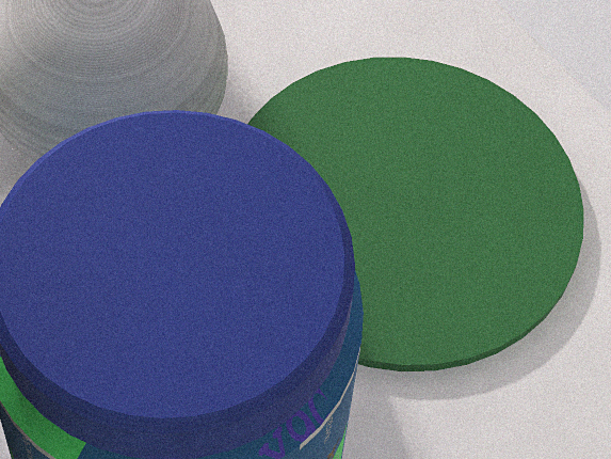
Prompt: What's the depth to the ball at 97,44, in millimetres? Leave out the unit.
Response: 384

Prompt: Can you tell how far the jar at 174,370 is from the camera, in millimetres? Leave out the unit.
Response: 264

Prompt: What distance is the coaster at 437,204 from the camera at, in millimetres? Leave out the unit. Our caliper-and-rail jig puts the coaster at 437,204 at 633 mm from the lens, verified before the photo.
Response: 633

